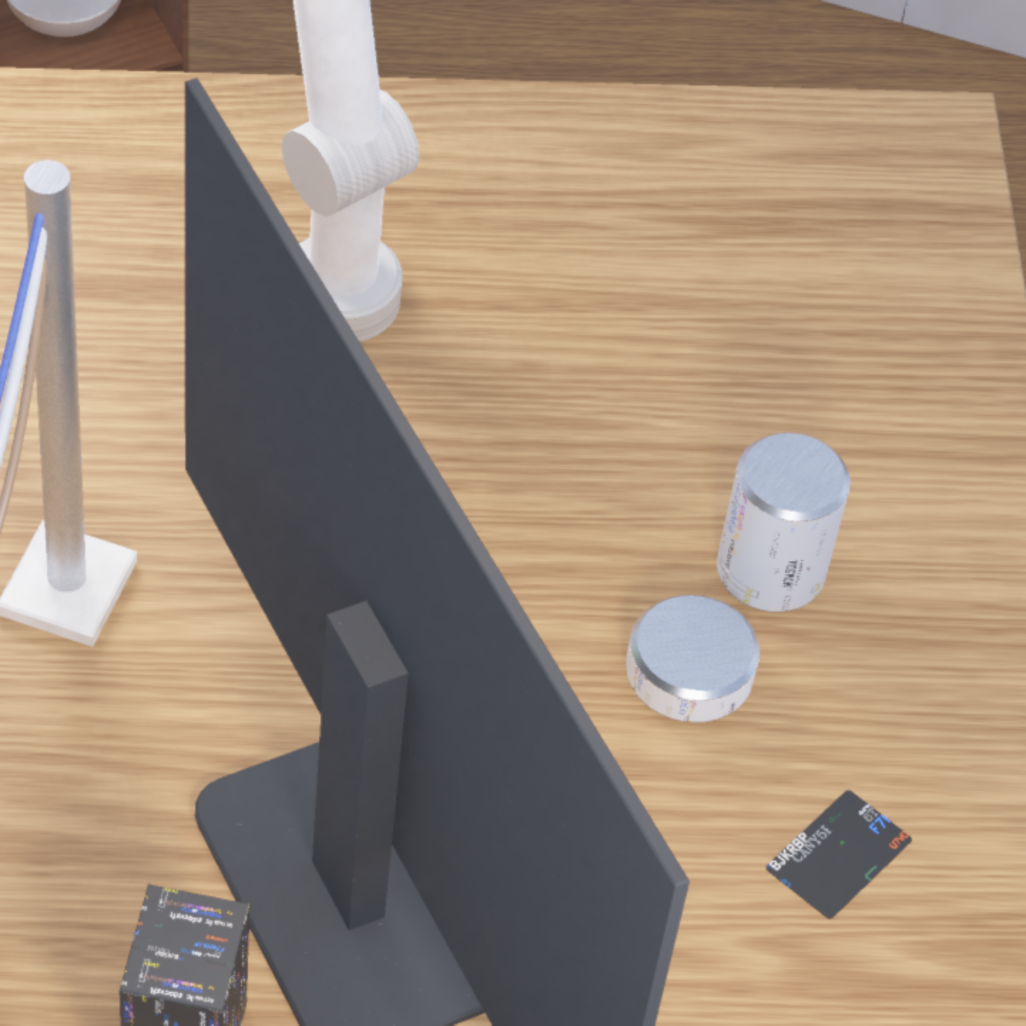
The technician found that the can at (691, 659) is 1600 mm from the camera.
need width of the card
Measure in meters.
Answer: 0.04 metres
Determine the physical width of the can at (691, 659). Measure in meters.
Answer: 0.06 metres
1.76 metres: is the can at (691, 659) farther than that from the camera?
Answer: no
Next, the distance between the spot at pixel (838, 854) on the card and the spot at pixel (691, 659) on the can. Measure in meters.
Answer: 0.12 metres
